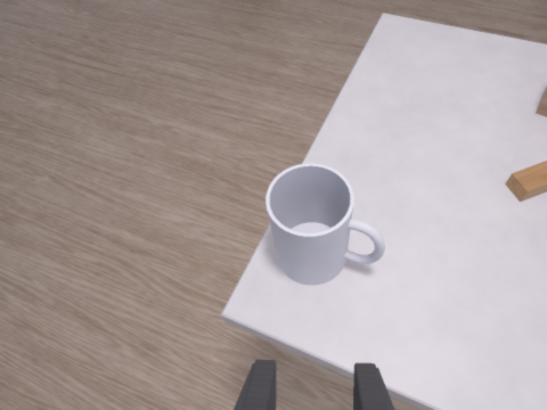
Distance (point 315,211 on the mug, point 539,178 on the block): 10.4 inches
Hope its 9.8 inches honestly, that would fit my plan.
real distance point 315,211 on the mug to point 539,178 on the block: 10.4 inches
